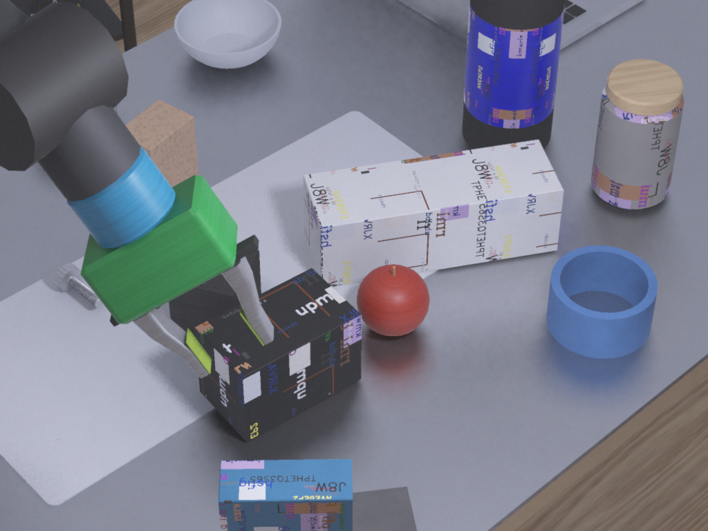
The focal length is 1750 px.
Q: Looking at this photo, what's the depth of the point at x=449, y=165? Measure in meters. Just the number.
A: 1.576
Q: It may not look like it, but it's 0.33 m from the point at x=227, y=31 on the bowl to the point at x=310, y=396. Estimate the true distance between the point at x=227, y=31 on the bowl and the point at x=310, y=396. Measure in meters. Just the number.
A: 0.33
